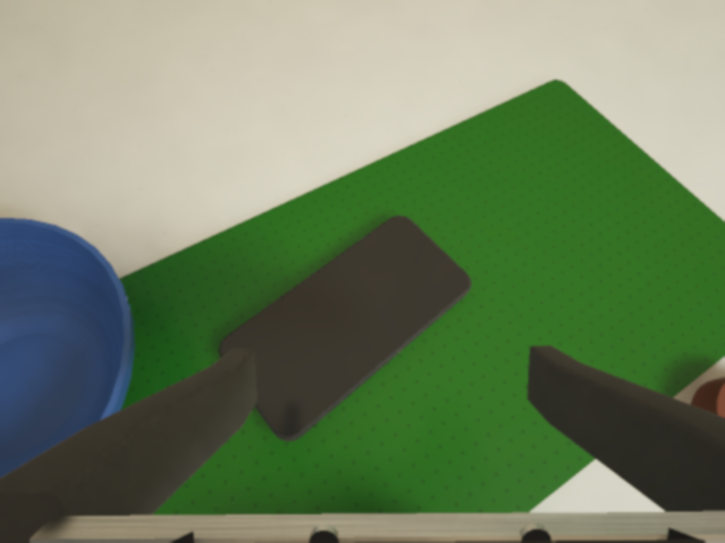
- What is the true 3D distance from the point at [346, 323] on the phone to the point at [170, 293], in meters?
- Approximately 0.11m.
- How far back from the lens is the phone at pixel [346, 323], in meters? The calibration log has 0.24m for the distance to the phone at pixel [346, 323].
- Using the given value, 0.24m.
